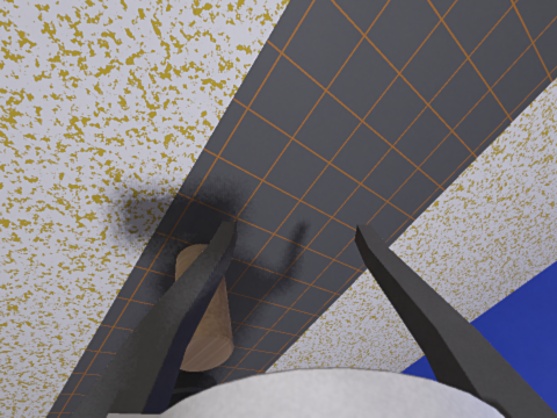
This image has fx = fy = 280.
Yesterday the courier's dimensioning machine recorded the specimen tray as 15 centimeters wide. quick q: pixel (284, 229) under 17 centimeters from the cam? No.
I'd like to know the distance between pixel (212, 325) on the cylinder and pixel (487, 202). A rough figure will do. Roughly 29 centimeters.
